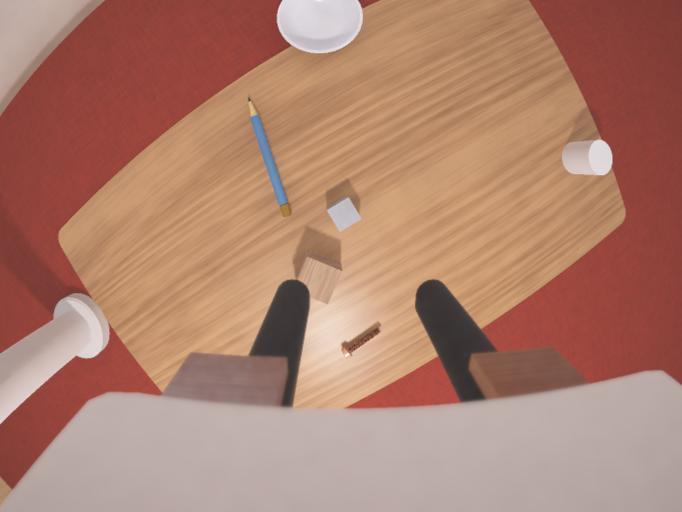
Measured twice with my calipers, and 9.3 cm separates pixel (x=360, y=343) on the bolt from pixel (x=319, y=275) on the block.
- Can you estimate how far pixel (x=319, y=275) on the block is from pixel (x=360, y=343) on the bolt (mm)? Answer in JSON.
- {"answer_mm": 93}
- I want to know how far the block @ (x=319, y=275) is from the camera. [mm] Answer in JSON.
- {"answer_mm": 319}
